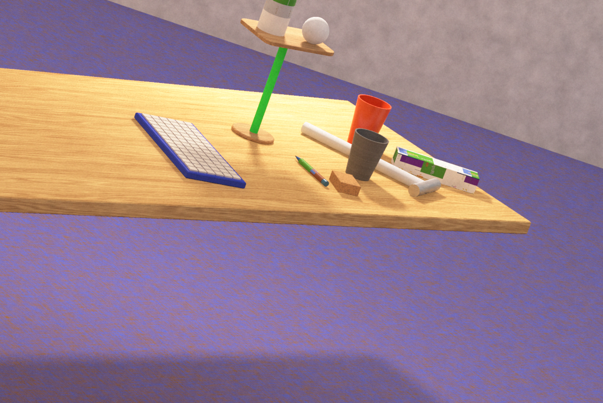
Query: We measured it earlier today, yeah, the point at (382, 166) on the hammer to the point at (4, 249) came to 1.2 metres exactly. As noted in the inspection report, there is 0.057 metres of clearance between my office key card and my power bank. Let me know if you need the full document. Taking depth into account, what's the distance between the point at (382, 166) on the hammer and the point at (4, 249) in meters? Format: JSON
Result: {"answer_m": 1.2}
